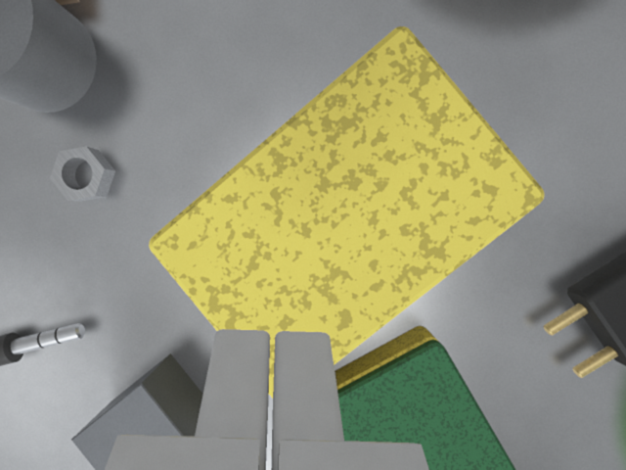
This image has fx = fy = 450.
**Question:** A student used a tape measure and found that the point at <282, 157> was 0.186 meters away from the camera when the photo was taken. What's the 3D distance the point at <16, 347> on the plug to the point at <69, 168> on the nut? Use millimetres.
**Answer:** 96 millimetres

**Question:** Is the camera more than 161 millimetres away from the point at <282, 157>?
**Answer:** Yes

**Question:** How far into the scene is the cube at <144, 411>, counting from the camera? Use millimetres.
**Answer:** 191 millimetres

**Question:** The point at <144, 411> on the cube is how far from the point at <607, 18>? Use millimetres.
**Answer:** 282 millimetres

